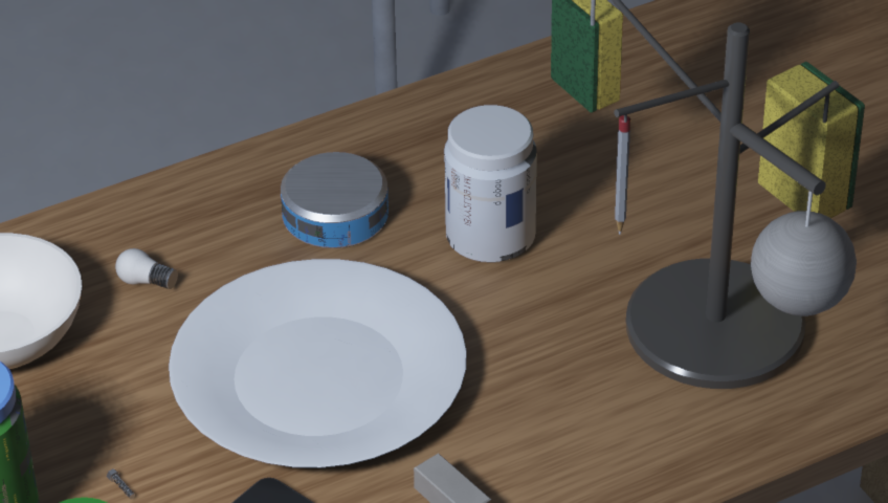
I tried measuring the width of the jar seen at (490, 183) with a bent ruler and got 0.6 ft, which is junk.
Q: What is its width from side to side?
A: I'd say 0.2 ft.
